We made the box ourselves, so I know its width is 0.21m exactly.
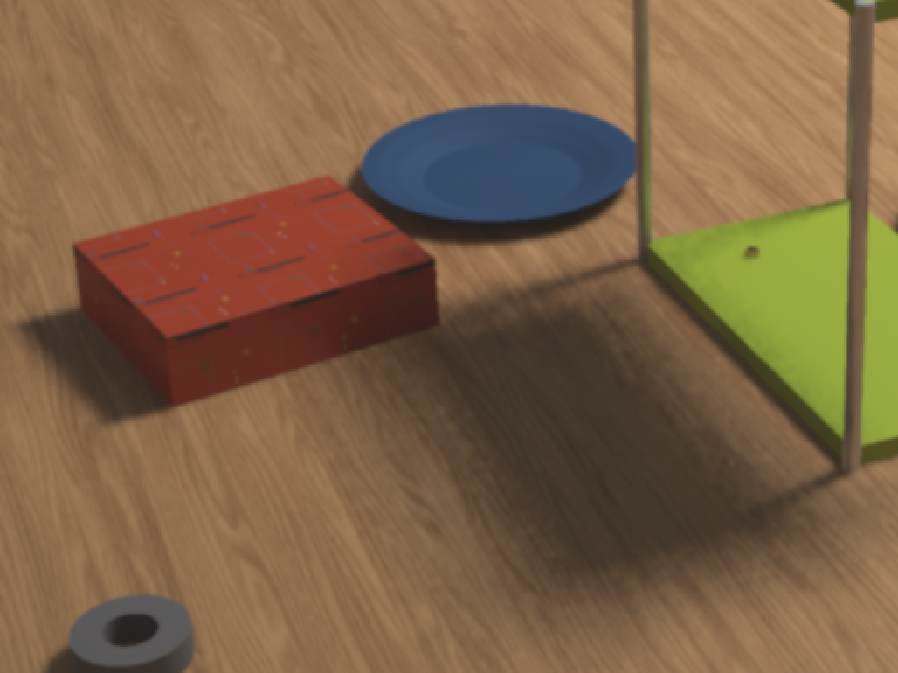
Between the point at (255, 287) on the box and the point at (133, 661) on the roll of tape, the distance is 0.34m.
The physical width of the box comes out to 0.21m.
